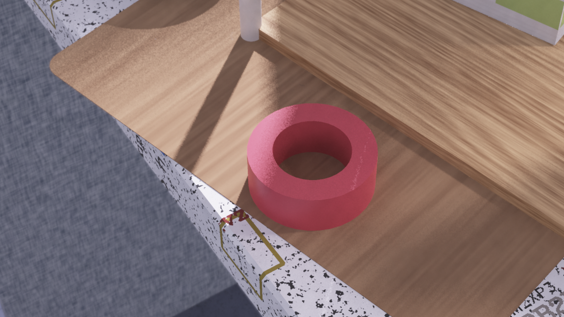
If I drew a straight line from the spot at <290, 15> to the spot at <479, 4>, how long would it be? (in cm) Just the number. 8.8
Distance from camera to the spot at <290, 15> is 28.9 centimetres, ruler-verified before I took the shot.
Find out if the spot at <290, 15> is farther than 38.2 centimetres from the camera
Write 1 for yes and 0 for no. 0
